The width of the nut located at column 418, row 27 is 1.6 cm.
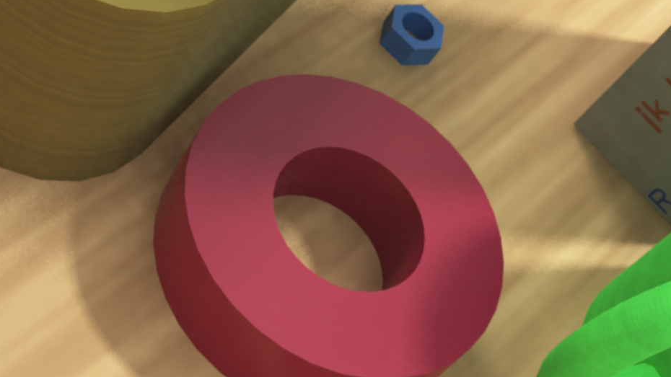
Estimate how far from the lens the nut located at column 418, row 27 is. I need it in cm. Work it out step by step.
Actual size ~ 1.6 cm (as stated)
Opposite edges: (388, 14), (434, 55)
Size in the image = sqrt((434 - 388)**2 + (55 - 14)**2) = 62 px
Focal length ~ 1360 px
Distance = focal length * actual size / size in the image = 1360 * 1.6 / 62 = 35.1 cm
